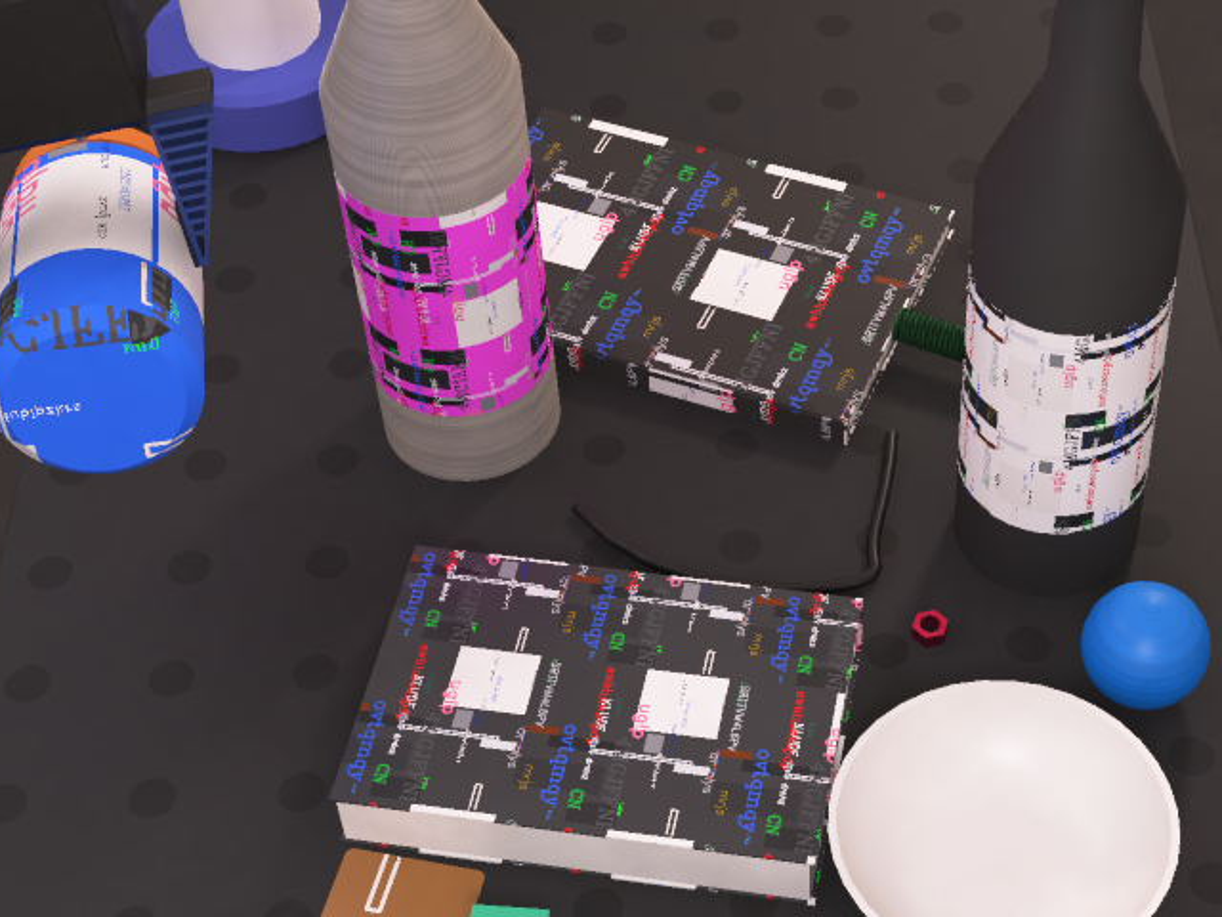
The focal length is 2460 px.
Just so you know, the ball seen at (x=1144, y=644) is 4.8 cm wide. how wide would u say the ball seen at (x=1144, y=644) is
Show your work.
Physical span ≈ 4.8 cm (from the question)
Answer: 4.8 cm
